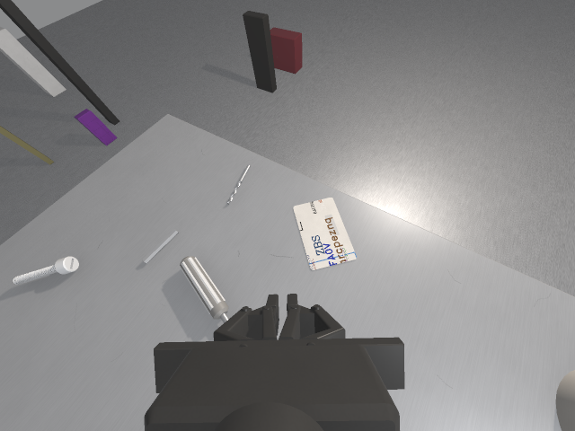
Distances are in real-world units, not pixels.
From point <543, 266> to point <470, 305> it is 1227 mm.
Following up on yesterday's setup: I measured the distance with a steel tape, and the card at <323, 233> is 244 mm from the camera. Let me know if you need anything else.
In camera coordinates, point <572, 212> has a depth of 1018 mm.
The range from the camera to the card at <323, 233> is 244 mm.
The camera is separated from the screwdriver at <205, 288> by 208 mm.
